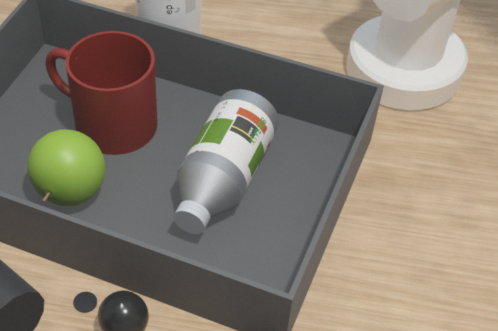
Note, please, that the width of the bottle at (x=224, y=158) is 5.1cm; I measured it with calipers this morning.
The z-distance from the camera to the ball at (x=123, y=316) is 56.4cm.
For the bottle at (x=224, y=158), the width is 5.1cm.
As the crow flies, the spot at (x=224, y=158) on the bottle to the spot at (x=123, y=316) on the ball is 14.1cm.
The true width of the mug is 7cm.
